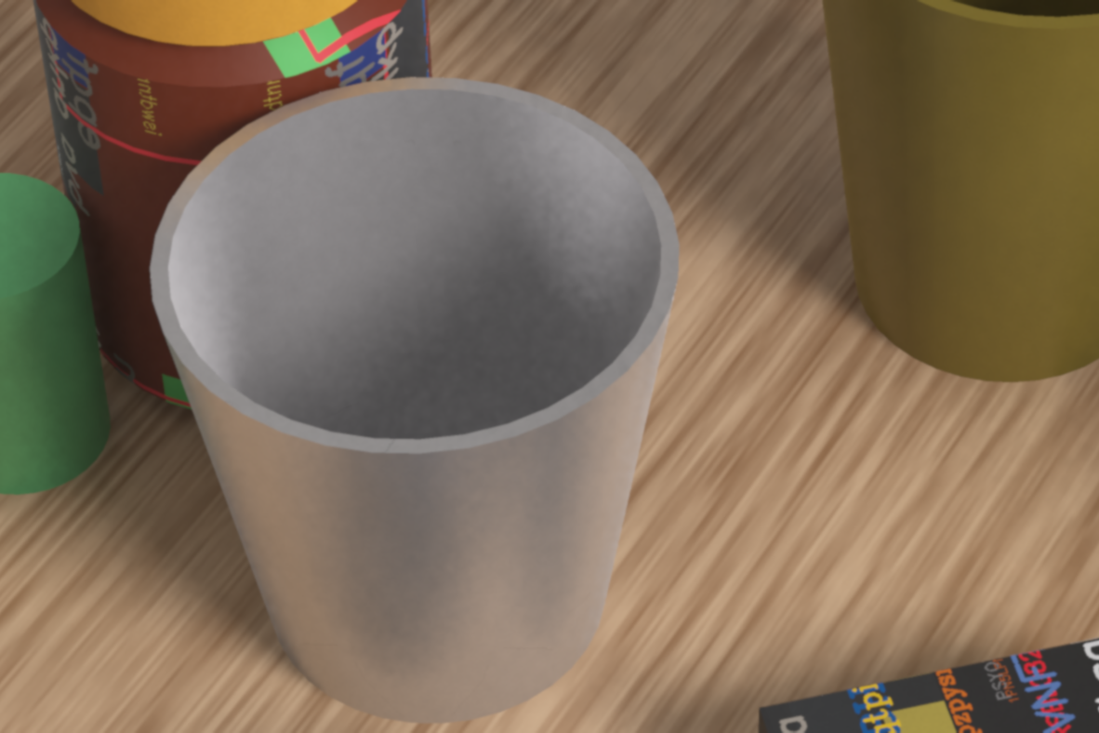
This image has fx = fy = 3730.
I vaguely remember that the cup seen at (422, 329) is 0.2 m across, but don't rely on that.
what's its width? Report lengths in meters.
0.082 m

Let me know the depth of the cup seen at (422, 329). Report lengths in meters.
0.682 m

